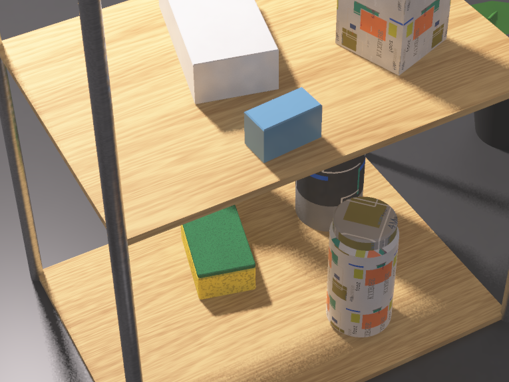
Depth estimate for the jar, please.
1153 millimetres

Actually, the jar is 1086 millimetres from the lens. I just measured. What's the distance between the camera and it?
1086 millimetres

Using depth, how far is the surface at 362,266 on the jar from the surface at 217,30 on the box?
269 millimetres

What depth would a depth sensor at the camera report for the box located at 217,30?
981 millimetres

